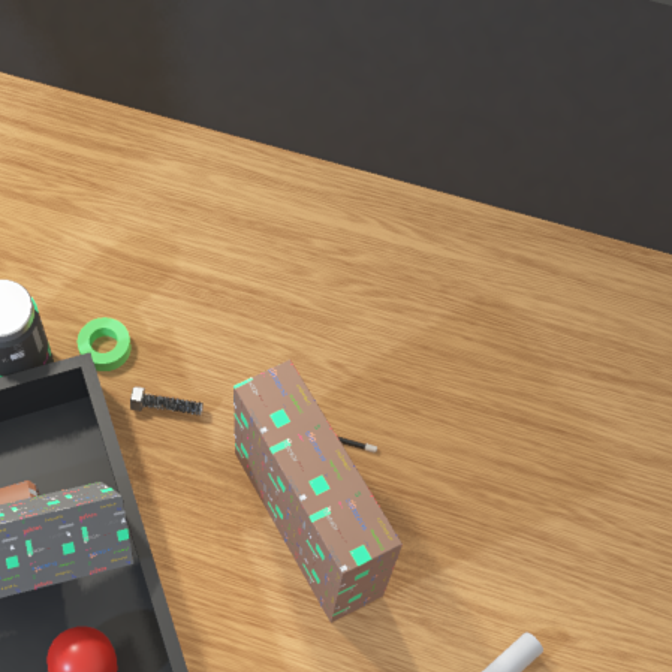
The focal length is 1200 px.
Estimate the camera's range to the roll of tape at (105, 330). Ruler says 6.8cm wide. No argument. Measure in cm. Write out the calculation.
True size ≈ 6.8 cm, as given
Endpoints: (78, 344), (129, 344)
Size in the image = 129 − 78 = 51 px
Depth = focal length × true size / size in the image = 1200 × 6.8 / 51 = 160.0 cm
